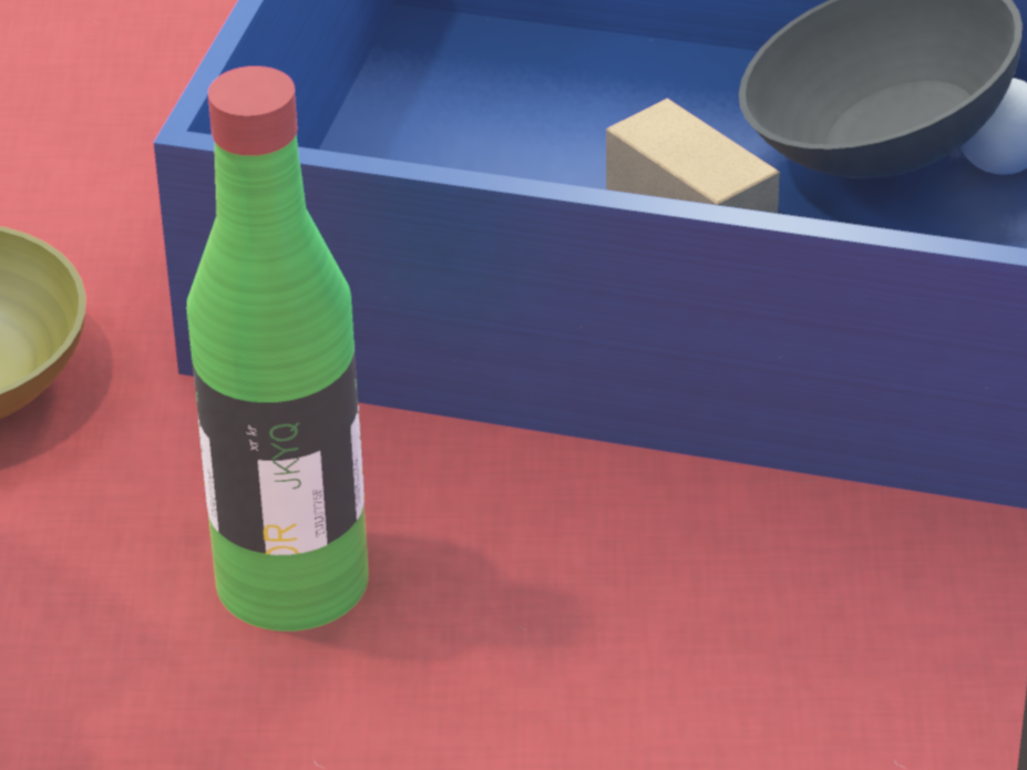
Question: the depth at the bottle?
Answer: About 1171 mm

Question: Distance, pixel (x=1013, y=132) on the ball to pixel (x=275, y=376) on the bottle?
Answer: About 419 mm

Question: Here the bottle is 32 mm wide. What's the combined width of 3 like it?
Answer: 96 mm

